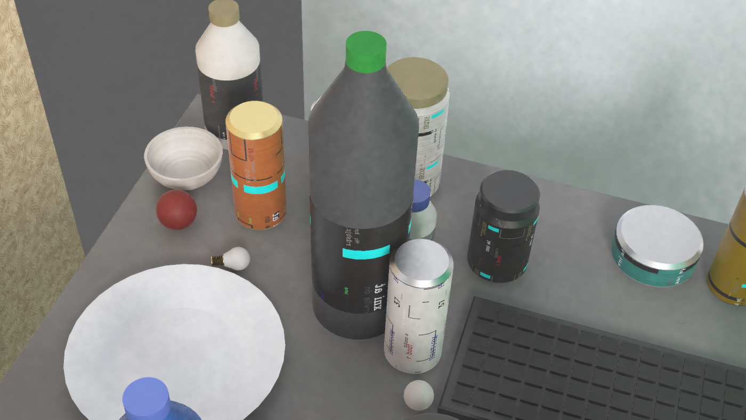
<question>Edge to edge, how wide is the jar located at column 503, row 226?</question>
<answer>5.8 centimeters.</answer>
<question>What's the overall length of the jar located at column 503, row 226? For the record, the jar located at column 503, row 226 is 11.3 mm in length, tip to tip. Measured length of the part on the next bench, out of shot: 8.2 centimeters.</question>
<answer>11.3 mm can't be right. It looks like about 11.3 centimeters.</answer>
